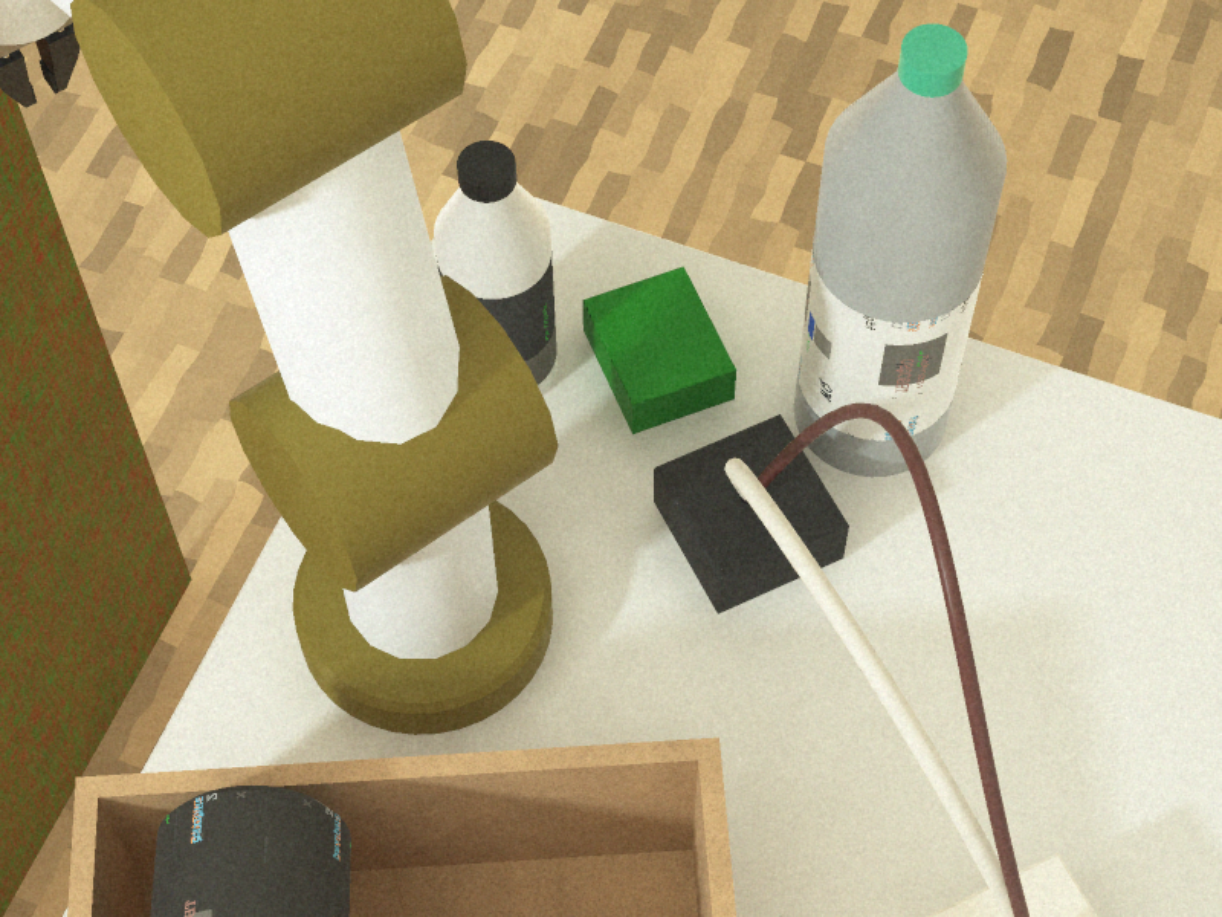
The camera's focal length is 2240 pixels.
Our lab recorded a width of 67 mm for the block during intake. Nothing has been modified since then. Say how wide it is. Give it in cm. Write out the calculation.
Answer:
True span = 6.7 cm (your figure)
No estimate is needed, so the answer is 6.7 cm.
